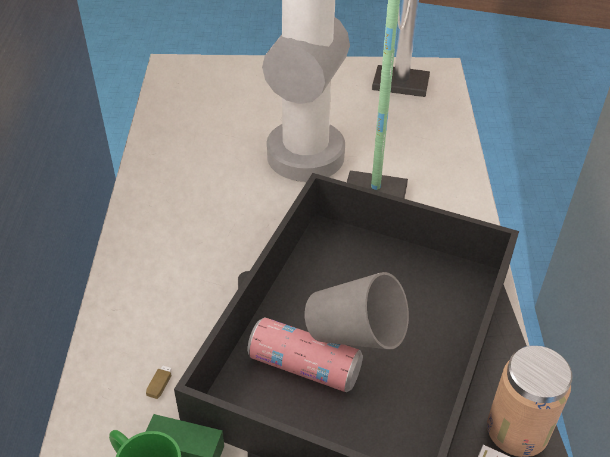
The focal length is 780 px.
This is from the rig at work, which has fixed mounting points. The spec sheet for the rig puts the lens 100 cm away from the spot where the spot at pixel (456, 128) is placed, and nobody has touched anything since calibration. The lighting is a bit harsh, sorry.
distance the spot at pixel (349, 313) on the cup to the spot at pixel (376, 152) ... 26.7 cm
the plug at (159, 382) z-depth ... 71.5 cm
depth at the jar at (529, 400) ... 61.4 cm
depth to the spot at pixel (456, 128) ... 100 cm
